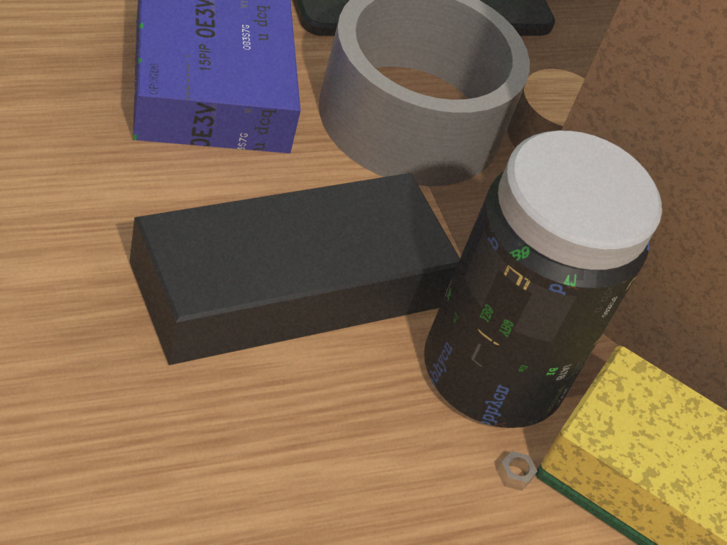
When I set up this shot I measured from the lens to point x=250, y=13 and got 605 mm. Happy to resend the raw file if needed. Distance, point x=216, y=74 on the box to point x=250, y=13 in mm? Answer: 49 mm.
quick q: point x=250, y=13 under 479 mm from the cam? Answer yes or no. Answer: No.
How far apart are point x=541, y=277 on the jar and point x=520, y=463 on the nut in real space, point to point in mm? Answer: 97 mm.
